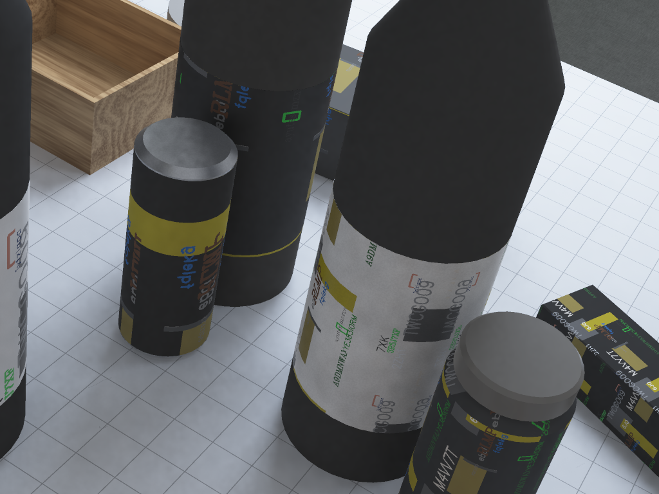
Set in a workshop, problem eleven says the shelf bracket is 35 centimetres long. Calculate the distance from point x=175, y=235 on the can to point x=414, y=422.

15.6 centimetres.

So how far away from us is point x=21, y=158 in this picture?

45.7 centimetres.

